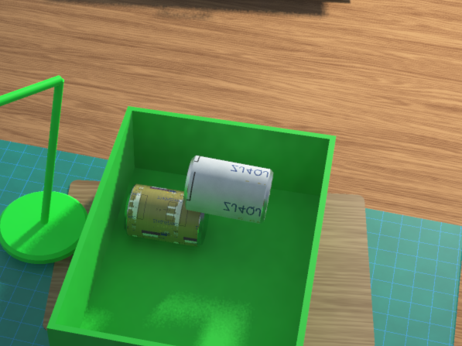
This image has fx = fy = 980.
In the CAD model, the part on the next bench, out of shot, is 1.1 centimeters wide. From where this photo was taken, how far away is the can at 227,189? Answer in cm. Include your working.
Actual size ≈ 7.3 cm
Edges: (222, 216), (232, 162)
Apparent size = sqrt((232 - 222)^2 + (216 - 162)^2) = 55 px
Distance from the camera = focal length * actual size / apparent size = 980 * 7.3 / 55 = 130.1 cm
